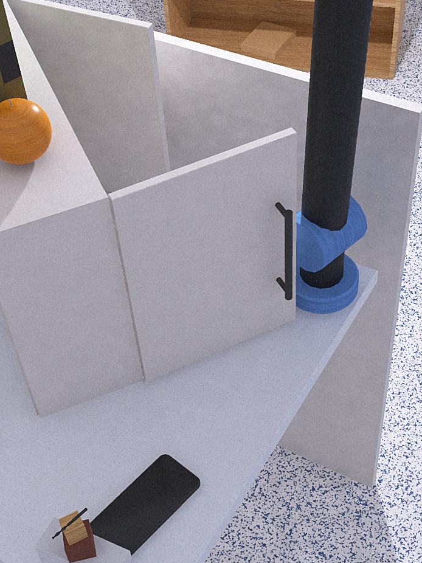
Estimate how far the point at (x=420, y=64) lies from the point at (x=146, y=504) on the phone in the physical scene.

2395 millimeters

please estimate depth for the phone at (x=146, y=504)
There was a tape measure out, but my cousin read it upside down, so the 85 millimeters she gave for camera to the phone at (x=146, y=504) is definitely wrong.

1217 millimeters

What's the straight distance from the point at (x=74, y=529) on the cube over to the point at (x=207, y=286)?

382 millimeters

